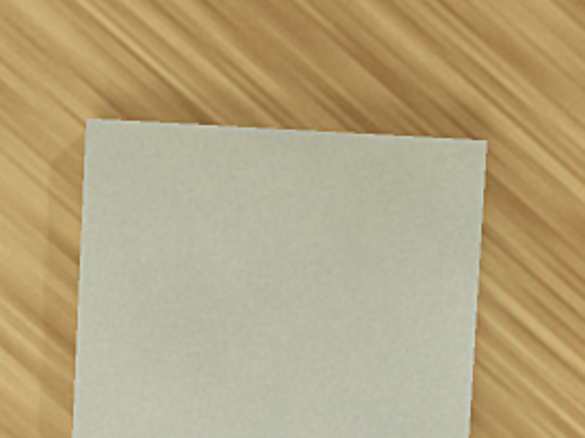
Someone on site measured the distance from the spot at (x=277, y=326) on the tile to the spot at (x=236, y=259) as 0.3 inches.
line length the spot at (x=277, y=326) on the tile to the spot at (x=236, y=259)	0.3 inches.
